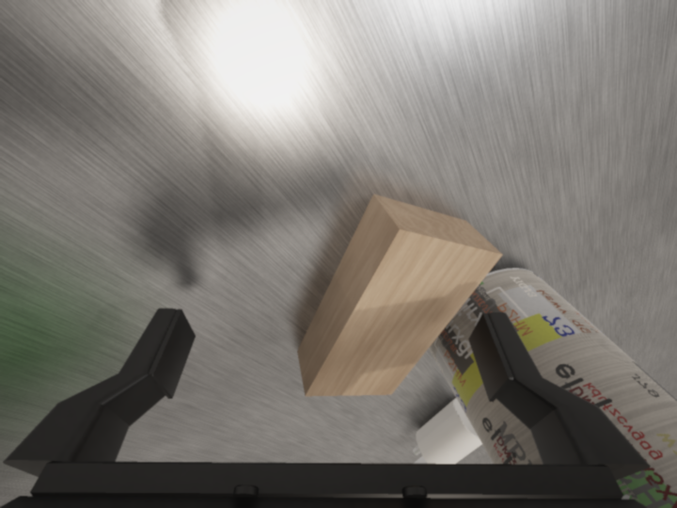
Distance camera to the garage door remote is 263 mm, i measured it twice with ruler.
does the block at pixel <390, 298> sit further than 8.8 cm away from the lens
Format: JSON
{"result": true}

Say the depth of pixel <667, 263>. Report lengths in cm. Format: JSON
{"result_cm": 19}

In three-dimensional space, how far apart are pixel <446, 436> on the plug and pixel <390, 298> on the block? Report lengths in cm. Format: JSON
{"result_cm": 16.3}

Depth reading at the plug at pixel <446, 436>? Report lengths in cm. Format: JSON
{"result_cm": 21.7}

